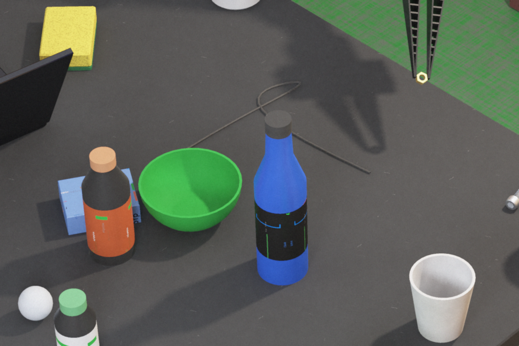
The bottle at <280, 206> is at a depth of 2.49 m.
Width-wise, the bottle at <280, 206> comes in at 0.06 m.
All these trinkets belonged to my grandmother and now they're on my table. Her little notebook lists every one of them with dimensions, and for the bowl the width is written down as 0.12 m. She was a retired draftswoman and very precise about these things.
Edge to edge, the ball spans 0.04 m.
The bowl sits 2.65 m from the camera.
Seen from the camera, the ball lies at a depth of 2.47 m.
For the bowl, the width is 0.12 m.
